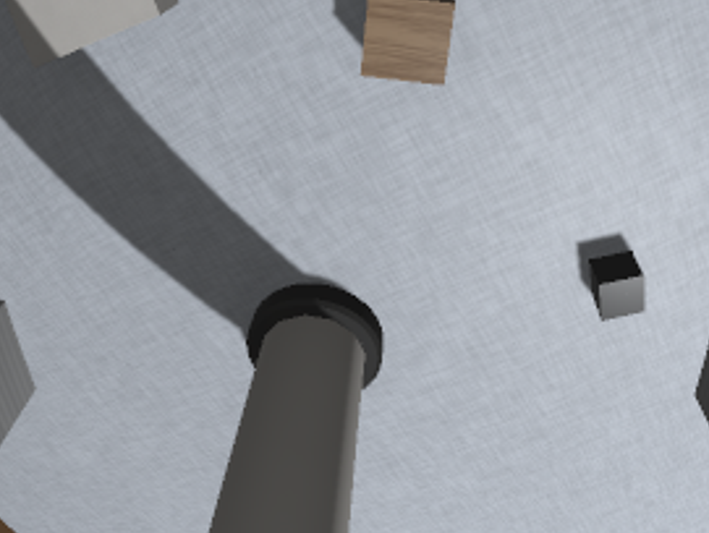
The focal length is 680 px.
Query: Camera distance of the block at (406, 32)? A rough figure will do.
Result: 30 cm.
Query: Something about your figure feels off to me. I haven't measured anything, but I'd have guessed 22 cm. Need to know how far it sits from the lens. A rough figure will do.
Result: 30 cm.
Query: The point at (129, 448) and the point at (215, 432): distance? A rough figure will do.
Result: 9 cm.
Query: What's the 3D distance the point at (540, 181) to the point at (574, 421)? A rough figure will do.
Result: 21 cm.
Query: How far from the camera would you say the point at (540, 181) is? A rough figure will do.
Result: 39 cm.
